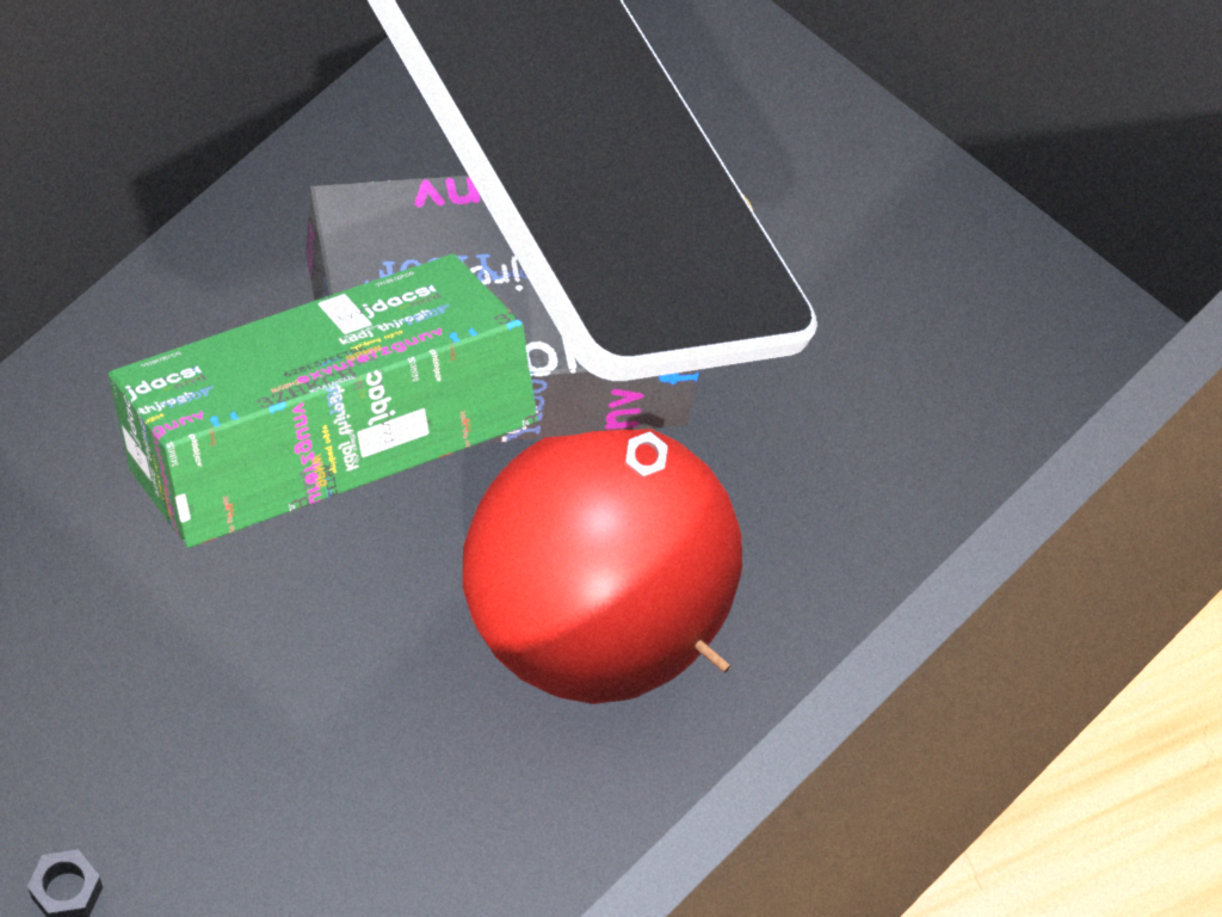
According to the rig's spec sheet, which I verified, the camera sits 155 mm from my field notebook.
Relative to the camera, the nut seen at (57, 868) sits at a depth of 994 mm.
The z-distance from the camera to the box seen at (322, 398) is 901 mm.
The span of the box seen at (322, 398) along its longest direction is 100 mm.
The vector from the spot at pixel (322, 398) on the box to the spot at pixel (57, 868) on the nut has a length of 169 mm.
